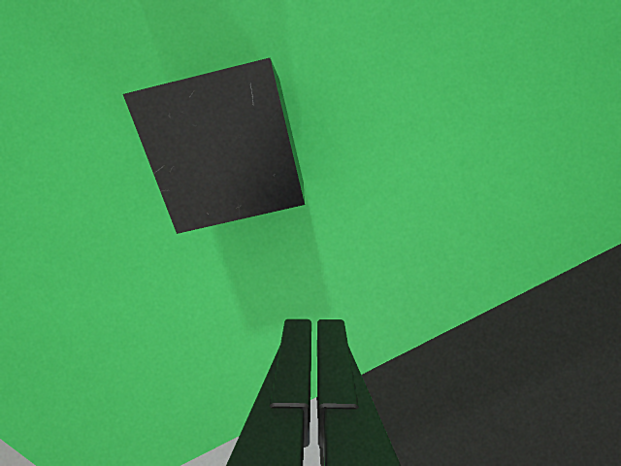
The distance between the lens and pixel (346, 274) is 7 inches.
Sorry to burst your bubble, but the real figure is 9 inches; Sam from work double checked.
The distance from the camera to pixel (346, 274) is 9 inches.
